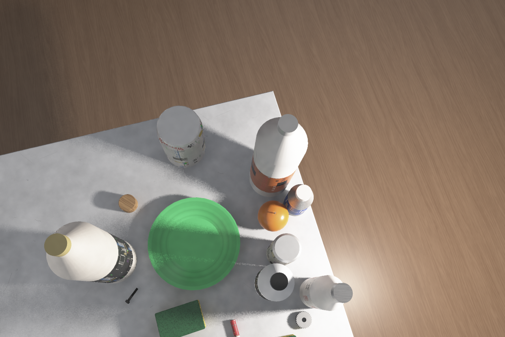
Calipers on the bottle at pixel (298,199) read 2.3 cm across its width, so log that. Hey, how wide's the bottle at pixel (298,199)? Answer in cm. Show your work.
Actual span = 2.3 cm (given)
Answer: 2.3 cm
